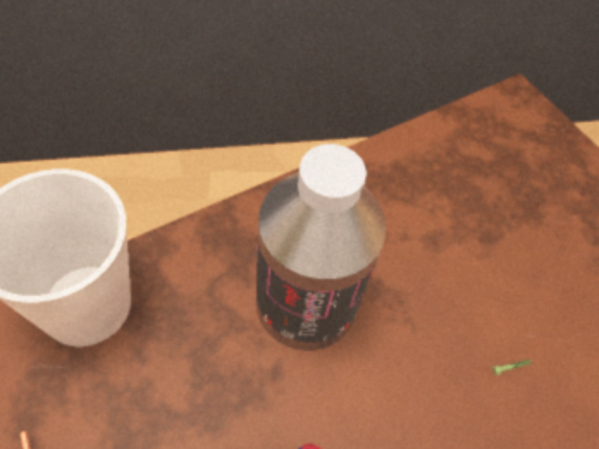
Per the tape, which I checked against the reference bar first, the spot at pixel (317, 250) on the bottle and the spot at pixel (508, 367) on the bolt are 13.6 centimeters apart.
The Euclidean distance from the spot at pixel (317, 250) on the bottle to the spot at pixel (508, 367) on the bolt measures 13.6 centimeters.
